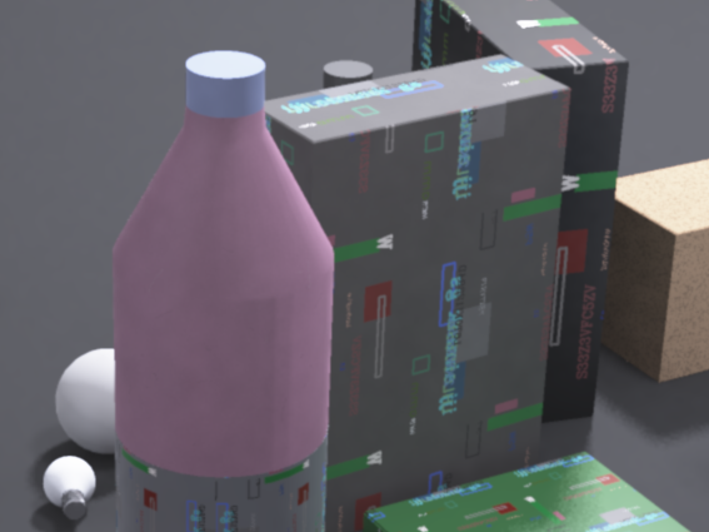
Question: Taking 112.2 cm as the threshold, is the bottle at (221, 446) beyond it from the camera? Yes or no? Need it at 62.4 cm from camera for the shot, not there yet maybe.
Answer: No

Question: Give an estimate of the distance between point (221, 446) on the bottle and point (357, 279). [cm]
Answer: 21.6 cm

